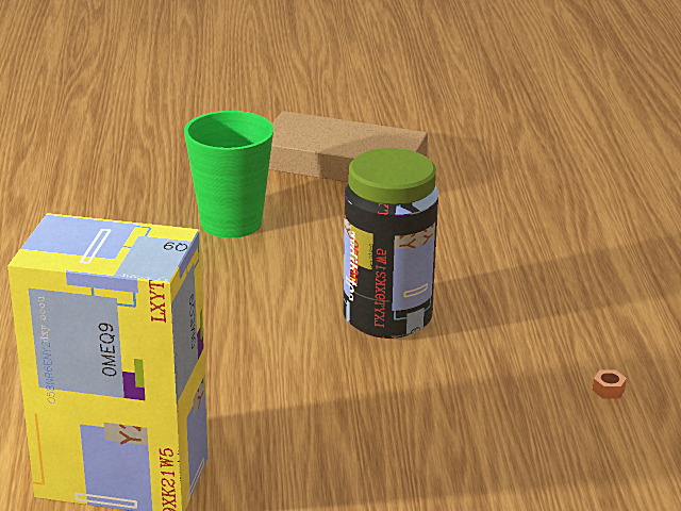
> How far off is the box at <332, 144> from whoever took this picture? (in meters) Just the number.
1.29
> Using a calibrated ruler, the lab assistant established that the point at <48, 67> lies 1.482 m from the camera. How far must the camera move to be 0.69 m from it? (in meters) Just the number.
0.792
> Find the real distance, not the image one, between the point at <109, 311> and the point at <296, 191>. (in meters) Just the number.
0.443
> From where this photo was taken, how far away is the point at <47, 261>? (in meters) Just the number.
0.843
